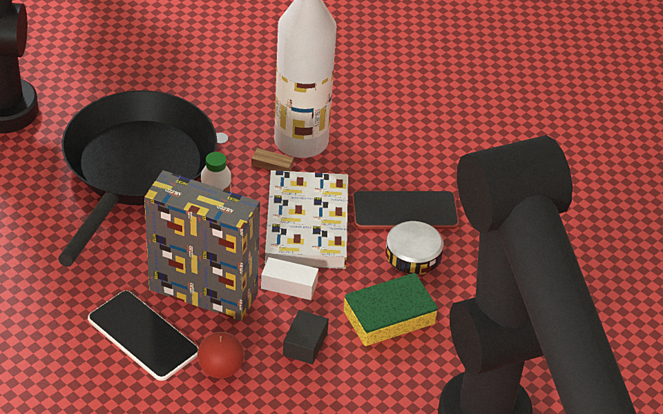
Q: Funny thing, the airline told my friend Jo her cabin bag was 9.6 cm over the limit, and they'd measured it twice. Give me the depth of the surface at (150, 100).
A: Somewhere near 241 cm.
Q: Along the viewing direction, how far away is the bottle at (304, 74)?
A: 226 cm.
